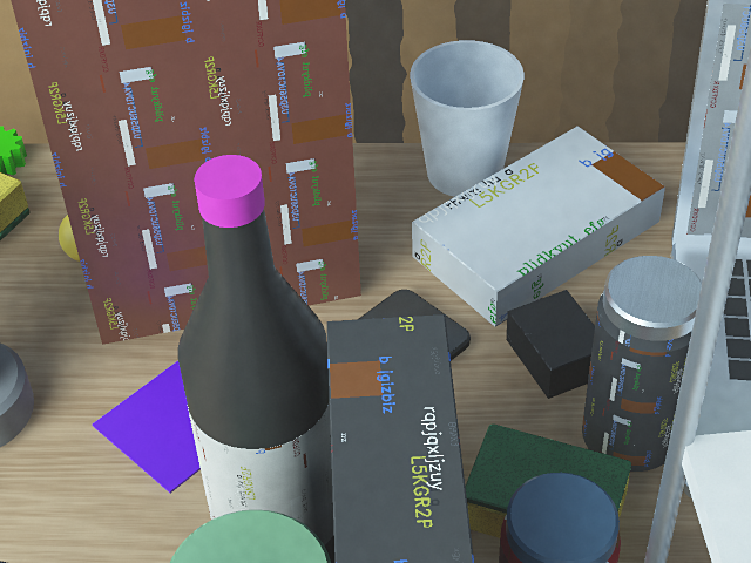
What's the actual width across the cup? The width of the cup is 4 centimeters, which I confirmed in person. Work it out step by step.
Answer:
Actual span ≈ 4.0 cm (from the question)
No estimate is needed, so the answer is 4.0 cm.
